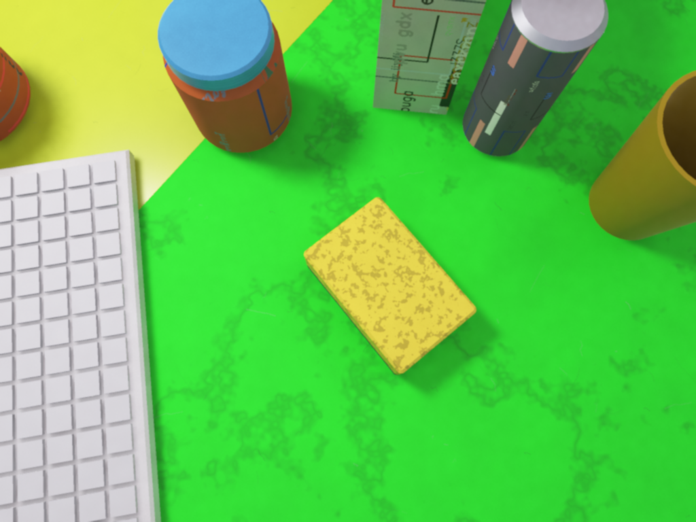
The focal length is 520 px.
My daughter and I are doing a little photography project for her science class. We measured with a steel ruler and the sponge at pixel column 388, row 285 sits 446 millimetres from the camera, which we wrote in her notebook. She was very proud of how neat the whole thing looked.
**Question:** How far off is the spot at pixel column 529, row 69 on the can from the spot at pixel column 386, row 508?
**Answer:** 371 millimetres

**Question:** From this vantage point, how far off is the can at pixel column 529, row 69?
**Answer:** 384 millimetres

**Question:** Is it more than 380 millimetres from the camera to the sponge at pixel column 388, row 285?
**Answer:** yes

